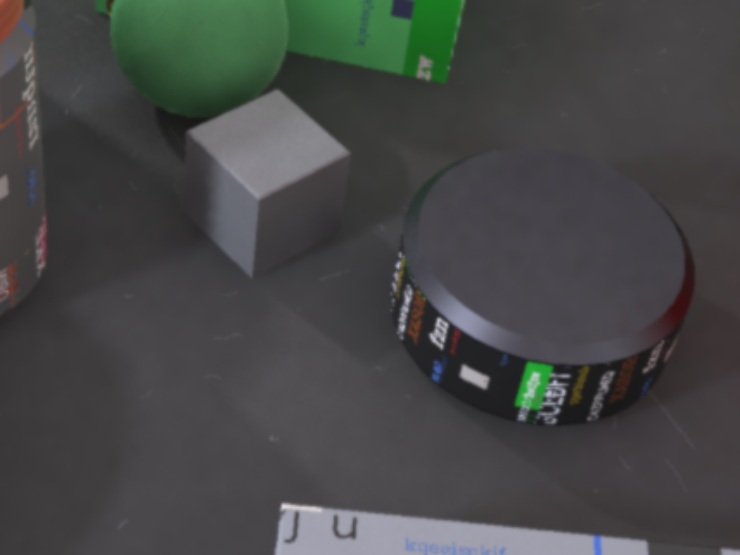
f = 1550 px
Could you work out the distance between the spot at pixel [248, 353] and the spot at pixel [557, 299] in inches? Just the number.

3.5

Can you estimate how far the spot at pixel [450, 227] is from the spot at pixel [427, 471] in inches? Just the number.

2.7

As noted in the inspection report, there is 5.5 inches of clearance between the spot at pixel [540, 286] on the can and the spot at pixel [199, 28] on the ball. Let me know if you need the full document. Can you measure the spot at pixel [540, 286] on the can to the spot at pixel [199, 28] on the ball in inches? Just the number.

5.5

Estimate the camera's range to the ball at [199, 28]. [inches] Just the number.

19.5

